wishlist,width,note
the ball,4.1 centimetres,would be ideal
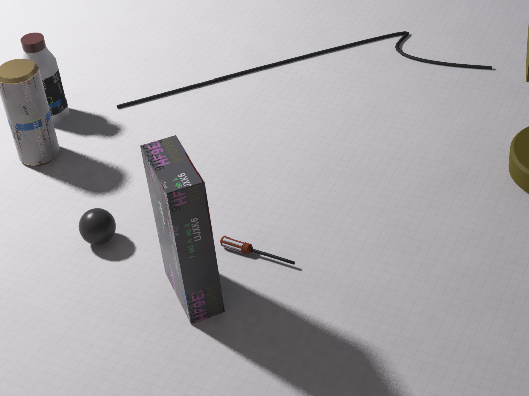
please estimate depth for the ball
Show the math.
Actual size ≈ 4.1 cm
Edge pixels: (78, 226), (115, 226)
Apparent size = 115 - 78 = 37 px
Focal length ≈ 1050 px
Depth = focal length * actual size / apparent size = 1050 * 4.1 / 37 = 116.4 cm
